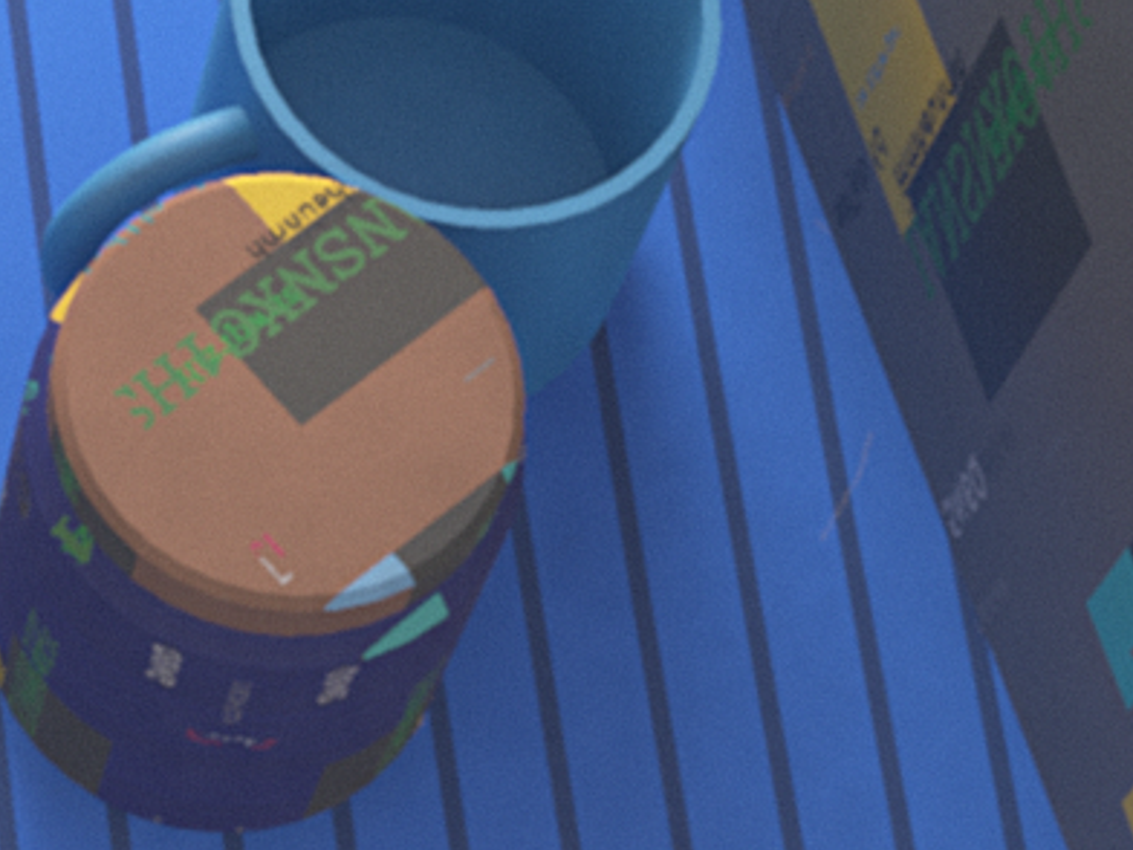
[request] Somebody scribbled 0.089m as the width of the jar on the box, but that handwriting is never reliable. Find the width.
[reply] ~0.081m
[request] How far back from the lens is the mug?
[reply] ~1.06m
